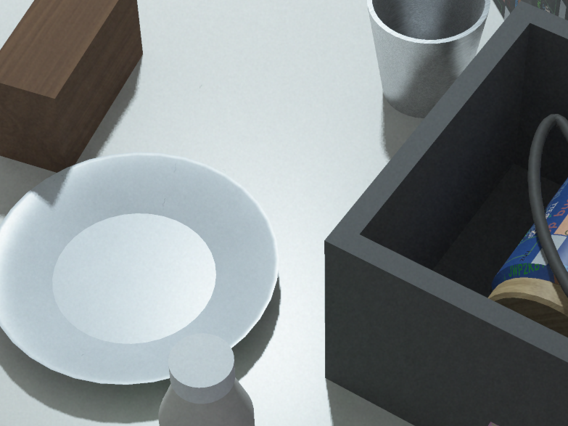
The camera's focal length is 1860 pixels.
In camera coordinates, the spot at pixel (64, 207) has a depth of 1.08 meters.
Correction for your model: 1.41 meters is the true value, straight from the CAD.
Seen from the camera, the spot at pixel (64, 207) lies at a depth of 1.41 meters.
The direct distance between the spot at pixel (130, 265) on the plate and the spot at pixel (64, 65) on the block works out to 0.16 meters.
